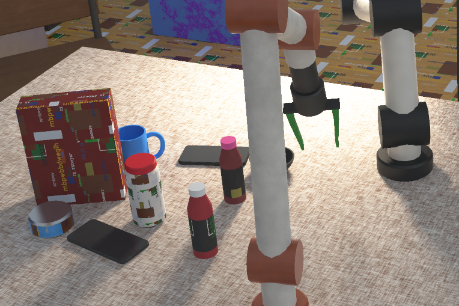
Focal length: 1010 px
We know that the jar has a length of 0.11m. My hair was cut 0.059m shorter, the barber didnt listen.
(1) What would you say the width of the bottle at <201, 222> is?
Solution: 0.03m
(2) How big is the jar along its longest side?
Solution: 0.11m
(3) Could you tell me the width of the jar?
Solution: 0.05m
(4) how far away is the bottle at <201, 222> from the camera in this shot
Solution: 1.37m
